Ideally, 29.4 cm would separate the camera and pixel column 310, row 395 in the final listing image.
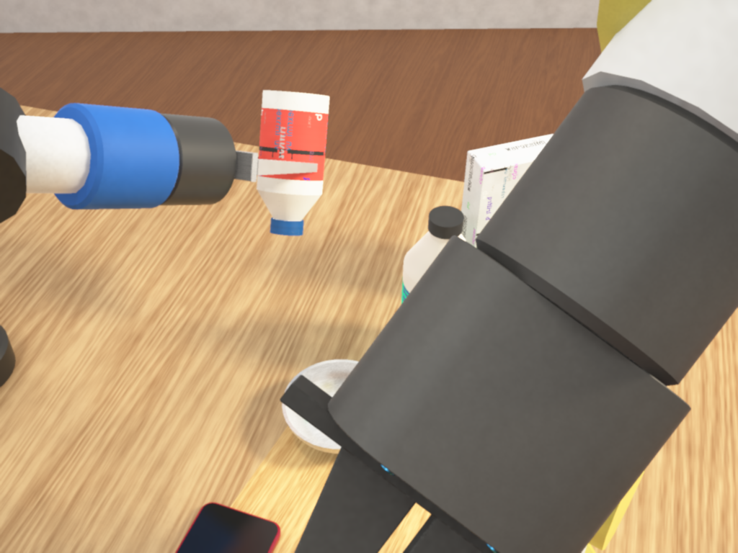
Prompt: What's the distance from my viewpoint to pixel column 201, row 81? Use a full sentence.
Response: Pixel column 201, row 81 sits 309 cm from the camera.

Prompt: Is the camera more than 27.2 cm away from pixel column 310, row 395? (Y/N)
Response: N

